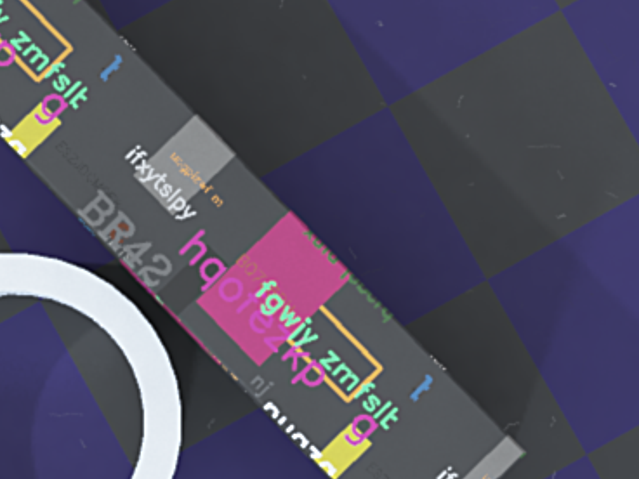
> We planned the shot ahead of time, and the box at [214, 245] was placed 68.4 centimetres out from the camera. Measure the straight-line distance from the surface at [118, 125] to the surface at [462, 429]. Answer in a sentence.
I get 11 centimetres.
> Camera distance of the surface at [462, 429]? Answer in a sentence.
That's 68.4 centimetres.
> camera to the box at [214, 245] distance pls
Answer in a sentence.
The depth is 68.4 centimetres.
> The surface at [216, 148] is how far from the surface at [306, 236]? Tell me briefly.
3 centimetres
